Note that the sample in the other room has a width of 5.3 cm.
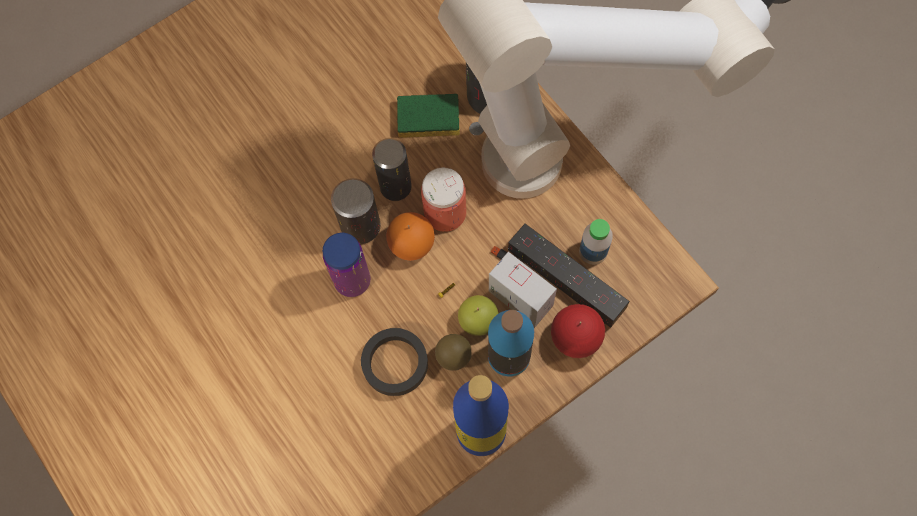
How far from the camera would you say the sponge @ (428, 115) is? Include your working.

Actual span ≈ 10.3 cm
Endpoints: (398, 116), (458, 114)
Span in the image = √((458 − 398)² + (116 − 114)²) = 60 px
Focal length ≈ 1040 px
Distance = focal length × actual span ÷ span in the image = 1040 × 10.3 ÷ 60 = 178.5 cm
